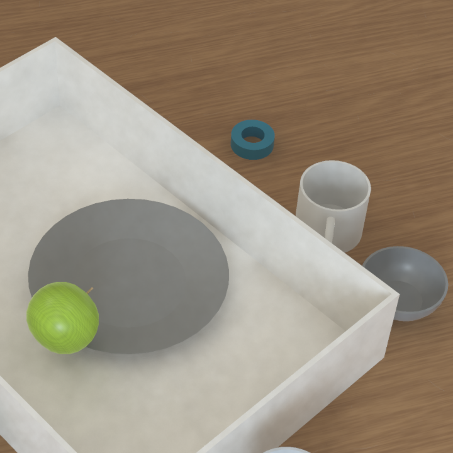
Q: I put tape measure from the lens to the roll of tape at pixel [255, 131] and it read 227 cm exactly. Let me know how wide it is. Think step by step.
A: Depth = 227.0 cm (as stated)
Edges: (230, 138), (274, 141)
Span in the image = √((274 − 230)² + (141 − 138)²) = 44 px
Focal length ≈ 1200 px
Real span = depth × span in the image ÷ focal length = 227.0 × 44 ÷ 1200 = 8.3 cm
